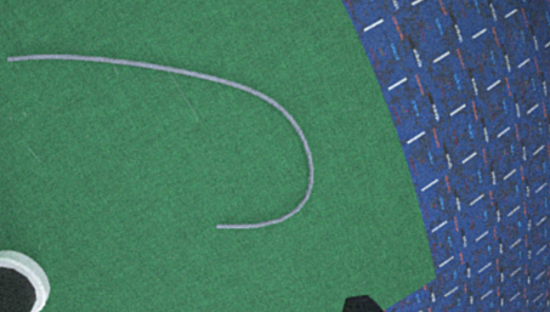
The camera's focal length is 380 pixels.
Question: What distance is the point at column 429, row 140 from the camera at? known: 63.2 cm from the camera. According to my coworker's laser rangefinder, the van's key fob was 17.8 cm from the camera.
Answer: 63.2 cm

